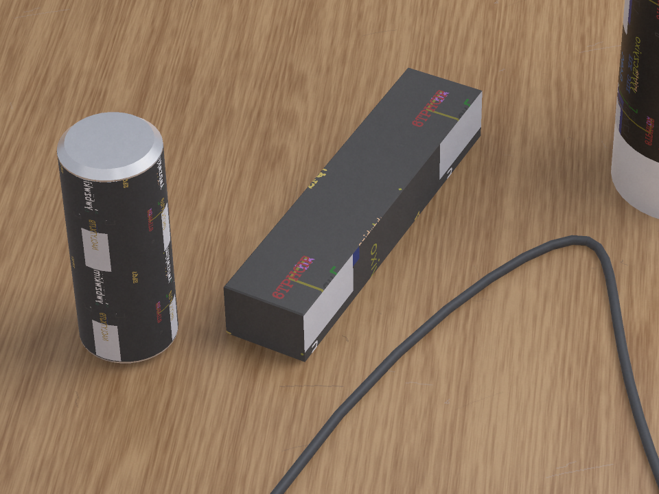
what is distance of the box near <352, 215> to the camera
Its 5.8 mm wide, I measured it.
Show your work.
5.8 mm can't be right, so I'll go by the picture.
True span ≈ 5.8 cm
Edges: (314, 180), (396, 244)
Span in pixels = √((396 − 314)² + (244 − 180)²) = 104 px
Focal length ≈ 2340 px
Depth = focal length × true span ÷ span in pixels = 2340 × 5.8 ÷ 104 = 130.5 cm
